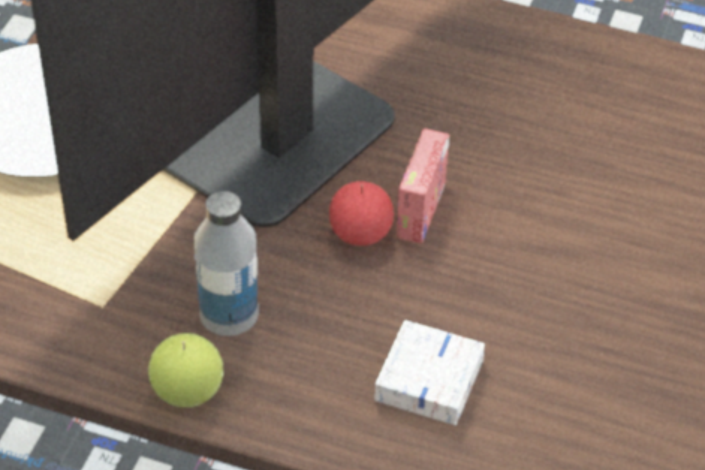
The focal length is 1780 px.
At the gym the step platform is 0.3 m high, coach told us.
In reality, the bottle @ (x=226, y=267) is 0.05 m wide.
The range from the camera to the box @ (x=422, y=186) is 1.7 m.
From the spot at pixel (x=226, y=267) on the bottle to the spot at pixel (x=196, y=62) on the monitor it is 0.2 m.
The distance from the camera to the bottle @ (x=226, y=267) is 1.59 m.
